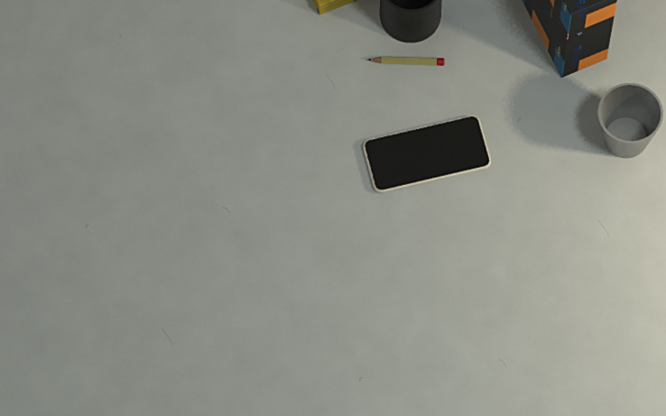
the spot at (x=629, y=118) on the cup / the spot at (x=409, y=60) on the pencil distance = 1 foot
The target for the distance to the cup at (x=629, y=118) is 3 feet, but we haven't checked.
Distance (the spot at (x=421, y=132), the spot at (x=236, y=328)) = 1 foot
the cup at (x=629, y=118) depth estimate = 14 feet
